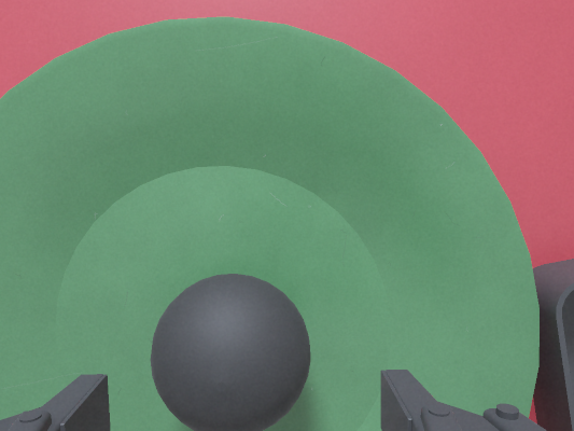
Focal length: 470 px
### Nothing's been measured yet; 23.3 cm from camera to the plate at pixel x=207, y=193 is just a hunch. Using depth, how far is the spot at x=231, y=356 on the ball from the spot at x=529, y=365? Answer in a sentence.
I get 11.7 cm.

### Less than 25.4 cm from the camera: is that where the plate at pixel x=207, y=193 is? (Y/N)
Y

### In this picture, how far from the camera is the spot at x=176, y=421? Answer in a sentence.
It's roughly 19.7 cm from the lens.

